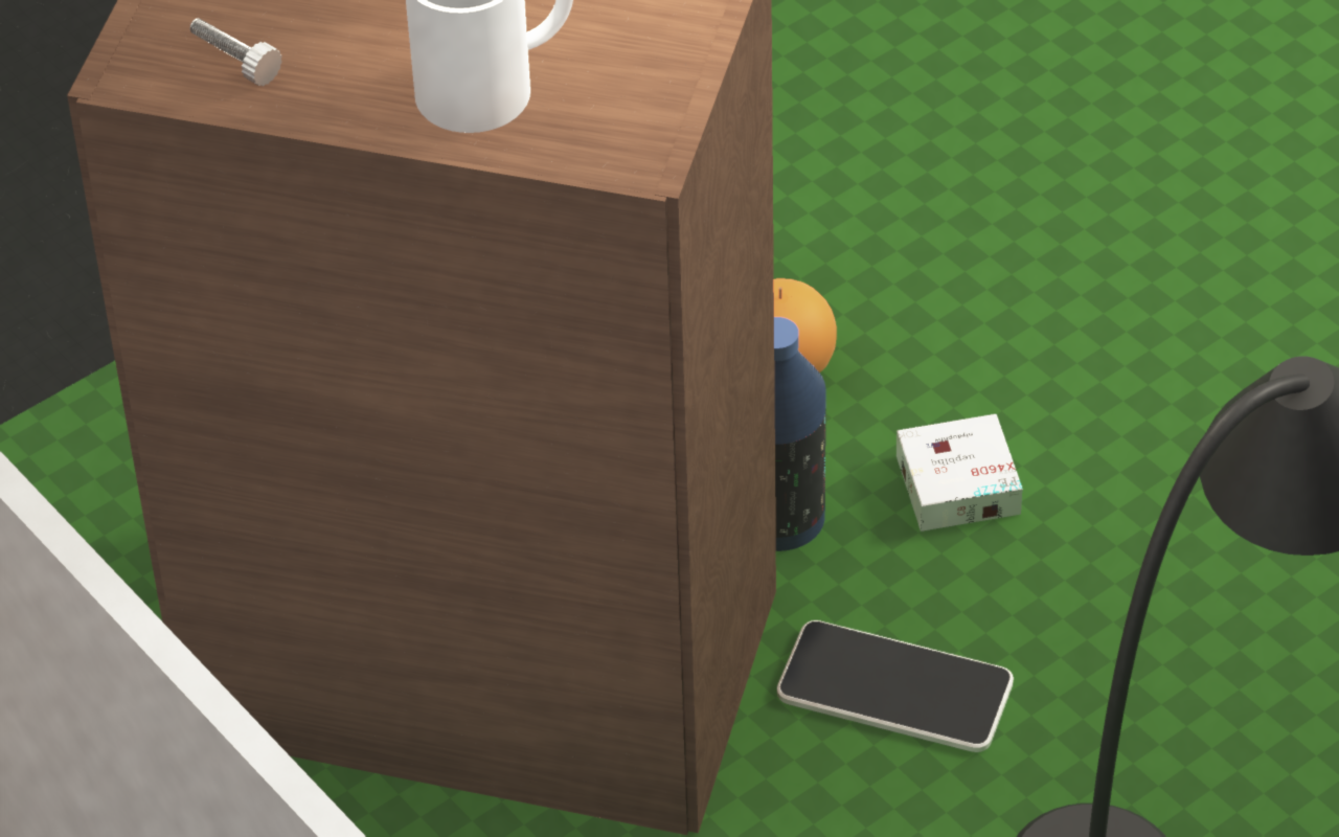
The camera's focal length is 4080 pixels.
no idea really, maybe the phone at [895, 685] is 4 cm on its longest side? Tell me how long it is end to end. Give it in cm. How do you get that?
Distance ≈ 283.8 cm
Opposite edges: (789, 658), (1001, 713)
Size in the image = √((1001 − 789)² + (713 − 658)²) = 219 px
Physical size = distance × size in the image ÷ focal length = 283.8 × 219 ÷ 4080 = 15.2 cm
